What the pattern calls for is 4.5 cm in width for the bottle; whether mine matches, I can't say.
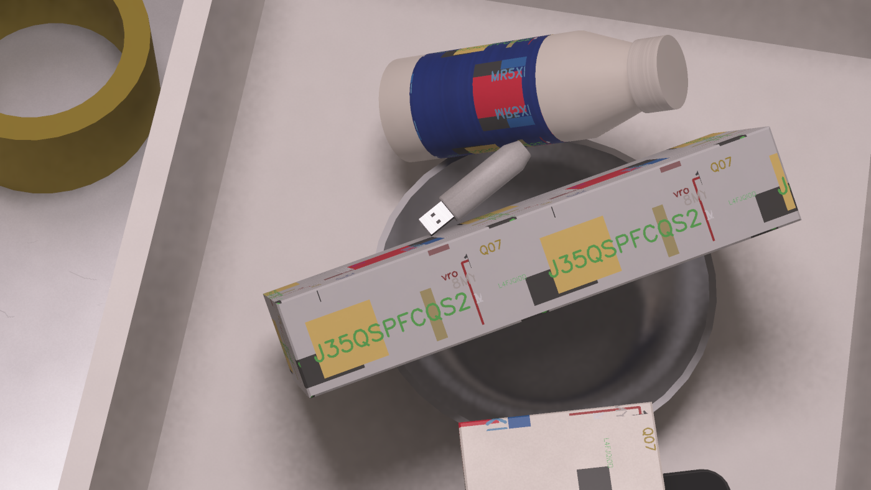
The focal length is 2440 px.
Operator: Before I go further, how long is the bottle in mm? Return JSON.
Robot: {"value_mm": 130}
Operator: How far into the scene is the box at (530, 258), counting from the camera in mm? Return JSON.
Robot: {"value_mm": 908}
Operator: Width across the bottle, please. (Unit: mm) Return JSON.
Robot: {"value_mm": 44}
